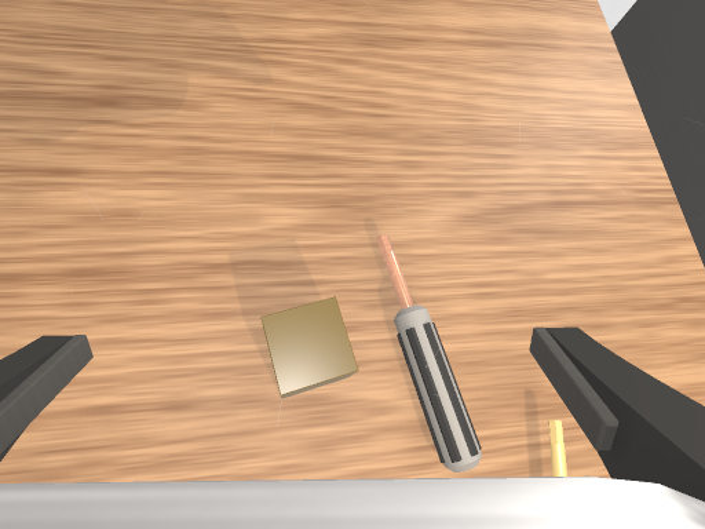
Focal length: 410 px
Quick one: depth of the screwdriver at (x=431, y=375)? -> 18.2 cm or so.
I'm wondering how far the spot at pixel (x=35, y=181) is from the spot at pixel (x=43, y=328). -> Roughly 7.7 cm in a straight line.
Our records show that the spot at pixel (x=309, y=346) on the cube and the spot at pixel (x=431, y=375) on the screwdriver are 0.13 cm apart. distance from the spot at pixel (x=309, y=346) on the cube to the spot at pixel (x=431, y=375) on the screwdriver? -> 0.13 cm can't be right. It looks like about 5.8 cm.
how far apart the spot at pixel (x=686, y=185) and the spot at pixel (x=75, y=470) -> I'd say 68.3 cm.
